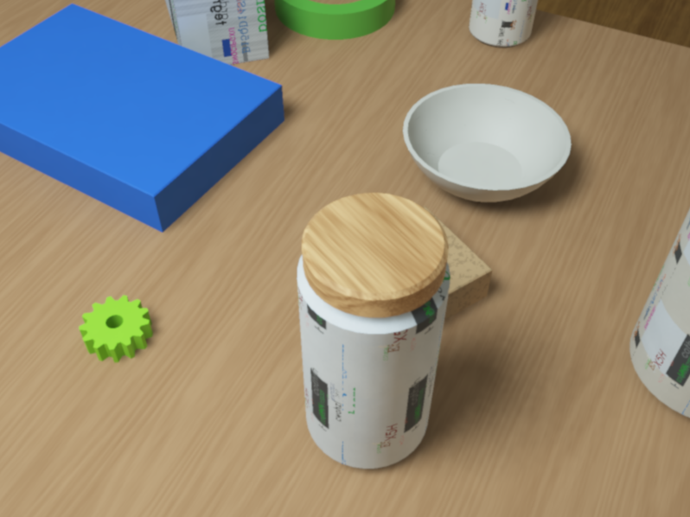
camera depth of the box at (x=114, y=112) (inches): 22
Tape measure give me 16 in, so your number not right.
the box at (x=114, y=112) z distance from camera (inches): 16
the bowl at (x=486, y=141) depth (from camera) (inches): 17
